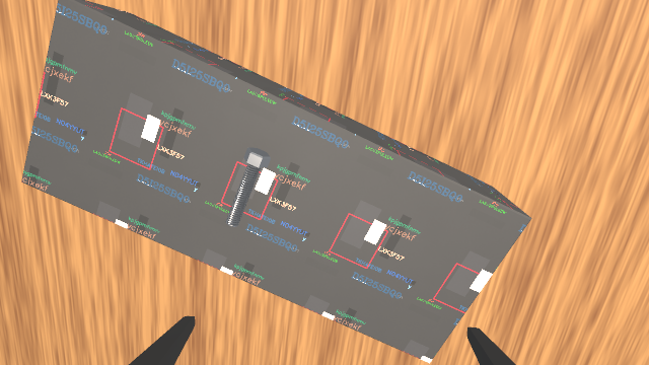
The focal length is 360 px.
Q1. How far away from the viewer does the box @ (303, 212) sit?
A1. 16.4 centimetres

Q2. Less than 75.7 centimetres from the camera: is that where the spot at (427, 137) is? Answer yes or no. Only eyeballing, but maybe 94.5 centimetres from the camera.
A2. yes

